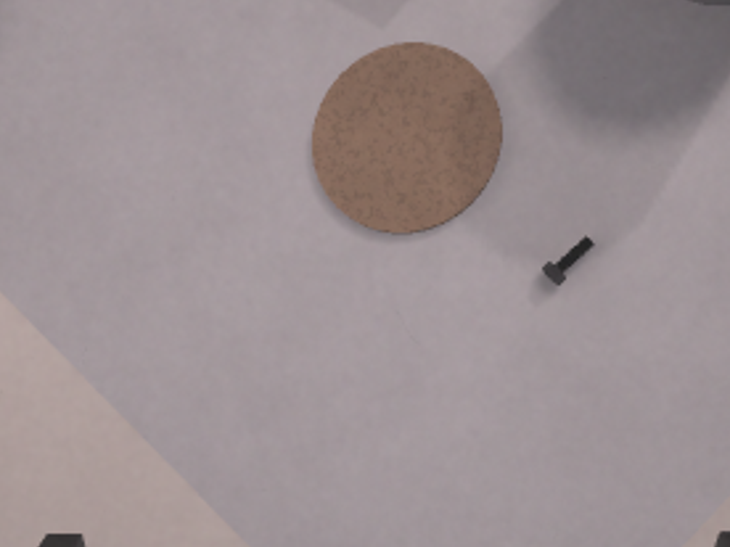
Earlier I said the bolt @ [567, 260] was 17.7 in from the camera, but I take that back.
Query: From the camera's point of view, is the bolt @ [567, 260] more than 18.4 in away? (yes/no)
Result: no
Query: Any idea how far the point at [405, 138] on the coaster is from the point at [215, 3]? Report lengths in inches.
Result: about 5 in
